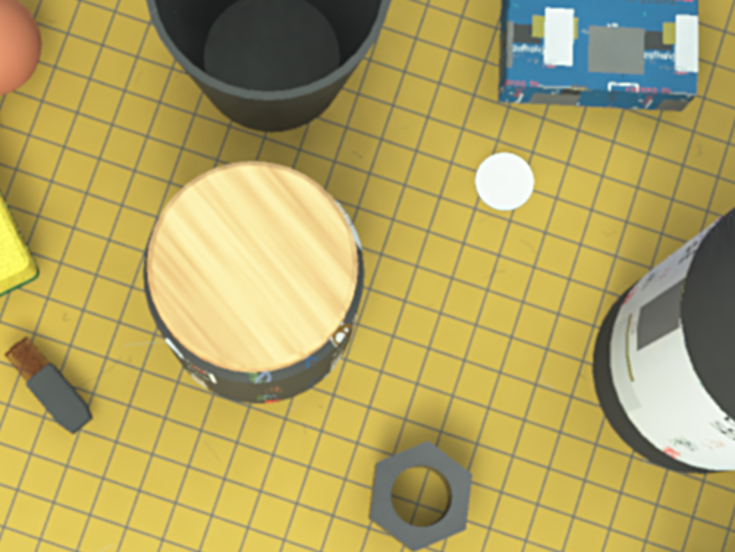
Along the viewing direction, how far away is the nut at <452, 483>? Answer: Relative to the camera, the nut at <452, 483> sits at a depth of 63.7 cm.
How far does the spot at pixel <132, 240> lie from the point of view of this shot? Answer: The scene depth at the spot at pixel <132, 240> is 66.8 cm.
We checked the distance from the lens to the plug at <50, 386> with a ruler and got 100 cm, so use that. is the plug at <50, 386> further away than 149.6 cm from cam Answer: no
